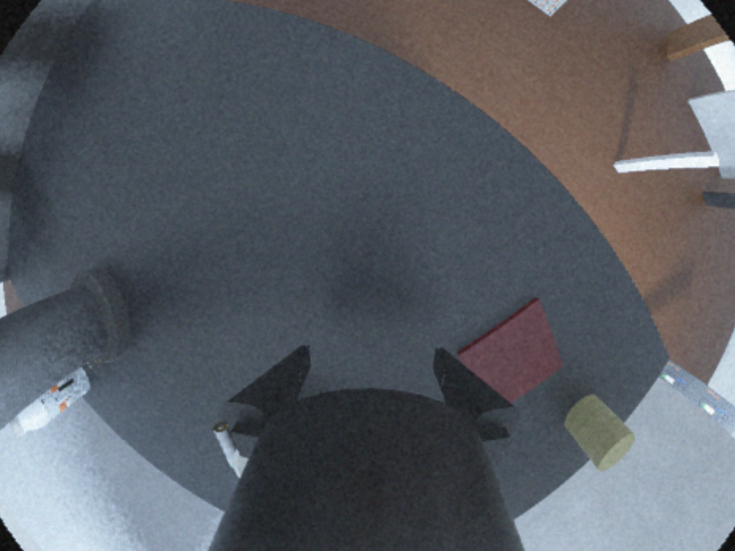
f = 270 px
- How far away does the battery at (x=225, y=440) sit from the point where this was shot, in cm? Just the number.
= 17.5
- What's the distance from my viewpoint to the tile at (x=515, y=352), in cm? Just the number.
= 15.8
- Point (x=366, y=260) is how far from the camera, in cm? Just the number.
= 15.4
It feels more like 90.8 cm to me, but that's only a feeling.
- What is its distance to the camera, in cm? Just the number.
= 15.4
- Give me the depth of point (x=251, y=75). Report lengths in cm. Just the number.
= 13.1
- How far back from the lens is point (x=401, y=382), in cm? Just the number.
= 17
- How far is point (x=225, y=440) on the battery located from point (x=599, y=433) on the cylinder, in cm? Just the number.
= 30.7
